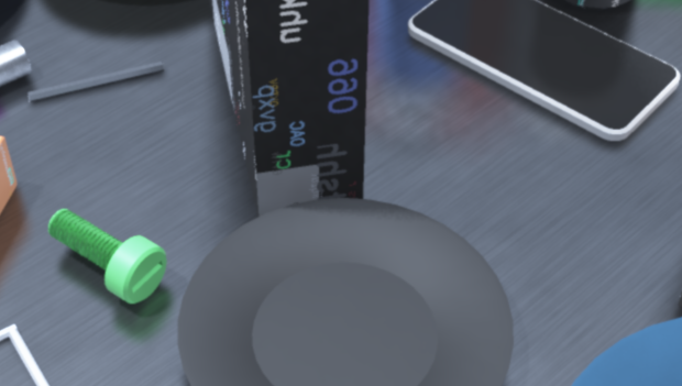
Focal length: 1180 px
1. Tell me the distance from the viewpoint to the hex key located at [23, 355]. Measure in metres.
About 0.543 m
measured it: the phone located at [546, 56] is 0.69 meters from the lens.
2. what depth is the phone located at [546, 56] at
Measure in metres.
0.69 m
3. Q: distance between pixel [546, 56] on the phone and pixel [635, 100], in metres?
About 0.059 m
